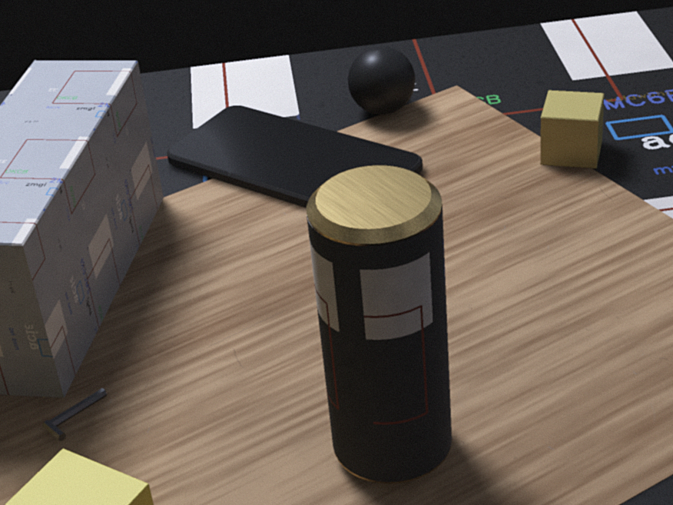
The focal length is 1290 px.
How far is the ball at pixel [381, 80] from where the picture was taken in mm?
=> 794 millimetres
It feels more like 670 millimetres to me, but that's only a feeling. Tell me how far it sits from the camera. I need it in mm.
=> 794 millimetres
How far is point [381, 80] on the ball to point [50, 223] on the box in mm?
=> 270 millimetres
